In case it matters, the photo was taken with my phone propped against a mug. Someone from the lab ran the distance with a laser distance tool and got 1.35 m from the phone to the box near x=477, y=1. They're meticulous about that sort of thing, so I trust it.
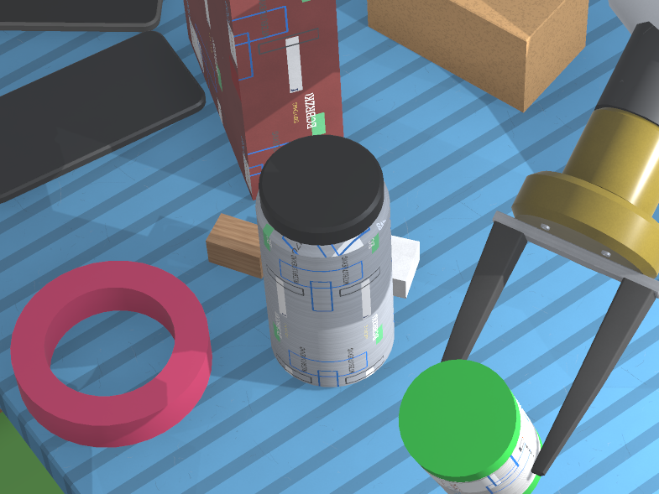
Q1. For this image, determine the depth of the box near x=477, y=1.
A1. 1.35 m.

